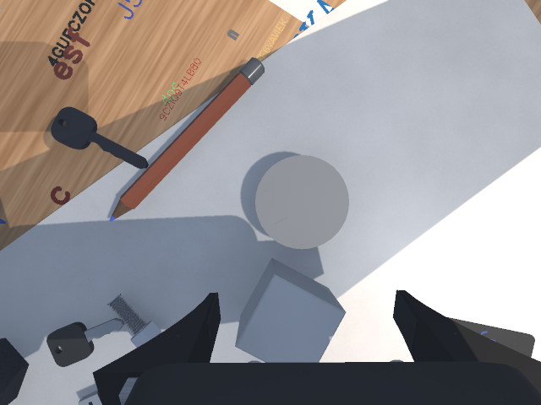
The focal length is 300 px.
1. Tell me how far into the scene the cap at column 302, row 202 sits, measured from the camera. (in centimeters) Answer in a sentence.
Along the camera's viewing axis, the cap at column 302, row 202 is 14.5 cm out.
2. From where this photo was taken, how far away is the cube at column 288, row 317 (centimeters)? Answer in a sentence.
The cube at column 288, row 317 is at a depth of 12.3 cm.
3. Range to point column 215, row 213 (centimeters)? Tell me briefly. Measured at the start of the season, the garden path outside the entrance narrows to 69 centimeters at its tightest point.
The depth of point column 215, row 213 is 15.6 cm.
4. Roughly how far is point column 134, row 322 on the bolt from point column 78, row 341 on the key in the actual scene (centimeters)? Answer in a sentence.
The direct distance between point column 134, row 322 on the bolt and point column 78, row 341 on the key works out to 3.3 cm.
